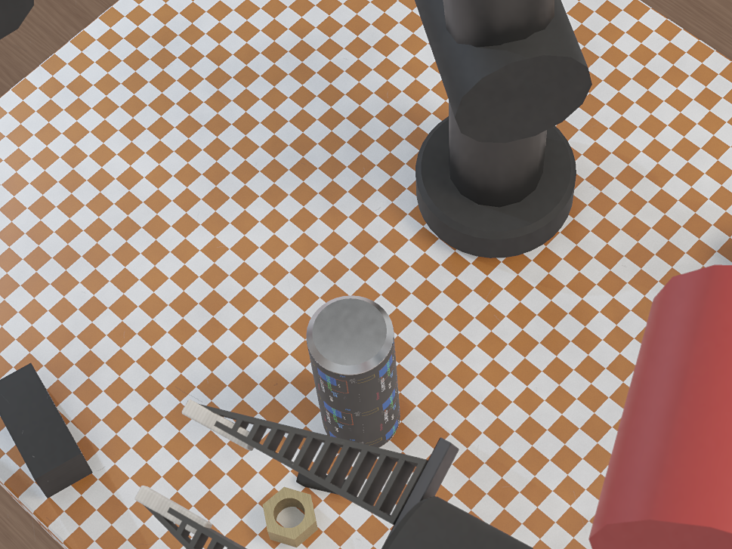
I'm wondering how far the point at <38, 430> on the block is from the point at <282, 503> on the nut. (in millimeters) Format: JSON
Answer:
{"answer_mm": 169}
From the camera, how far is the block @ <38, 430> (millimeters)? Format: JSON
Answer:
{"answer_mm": 1000}
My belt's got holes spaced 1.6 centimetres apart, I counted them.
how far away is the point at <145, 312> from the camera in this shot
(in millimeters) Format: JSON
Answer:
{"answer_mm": 1079}
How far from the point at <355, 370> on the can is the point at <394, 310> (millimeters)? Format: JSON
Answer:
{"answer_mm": 170}
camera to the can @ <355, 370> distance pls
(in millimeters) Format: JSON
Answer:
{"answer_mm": 904}
